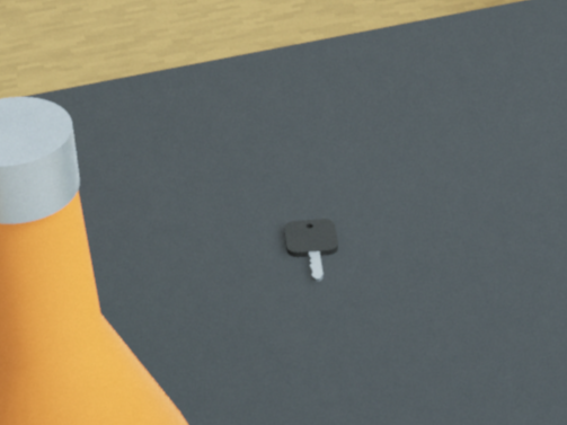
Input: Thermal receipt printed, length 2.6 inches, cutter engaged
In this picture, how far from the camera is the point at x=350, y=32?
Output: ~106.6 inches.
